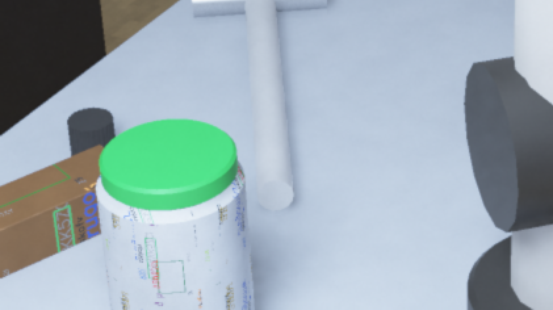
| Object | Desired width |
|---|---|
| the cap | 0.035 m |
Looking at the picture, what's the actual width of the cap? 0.032 m.
